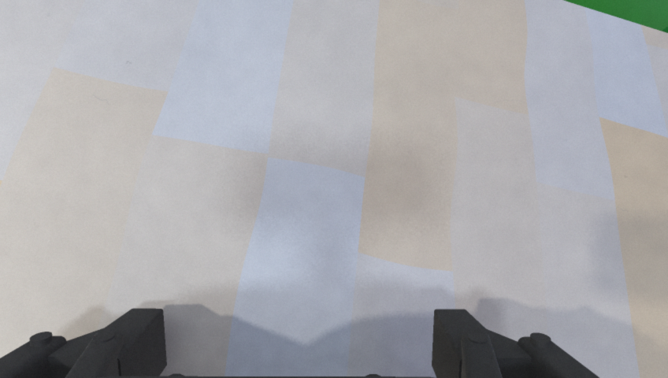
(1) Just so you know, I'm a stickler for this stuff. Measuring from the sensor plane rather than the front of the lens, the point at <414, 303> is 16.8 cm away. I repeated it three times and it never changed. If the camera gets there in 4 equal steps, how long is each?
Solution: 4.2 cm
